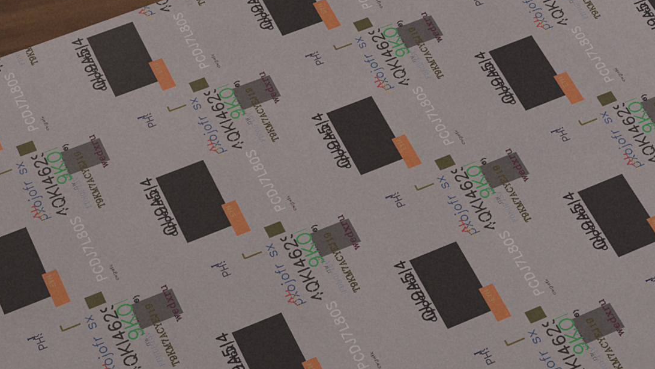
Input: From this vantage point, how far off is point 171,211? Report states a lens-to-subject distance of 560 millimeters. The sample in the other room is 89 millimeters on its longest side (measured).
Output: 560 millimeters
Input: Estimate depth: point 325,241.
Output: roughly 556 millimeters
